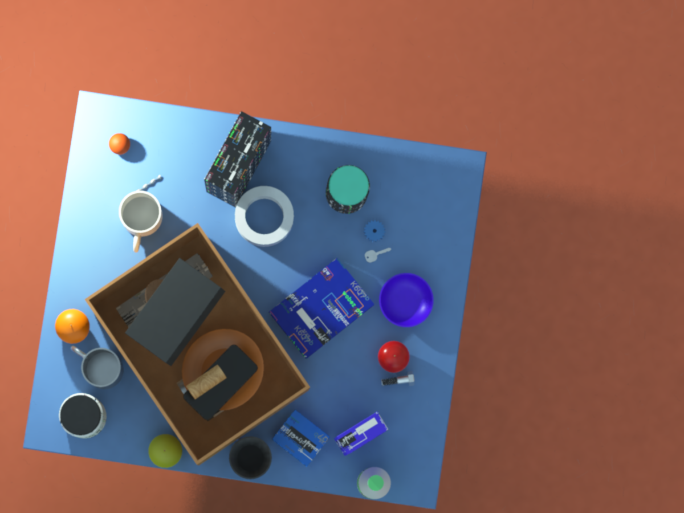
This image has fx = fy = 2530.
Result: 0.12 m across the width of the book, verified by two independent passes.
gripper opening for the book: 0.12 m
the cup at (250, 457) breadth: 0.08 m
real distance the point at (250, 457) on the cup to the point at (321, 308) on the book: 0.33 m
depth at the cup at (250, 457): 5.12 m
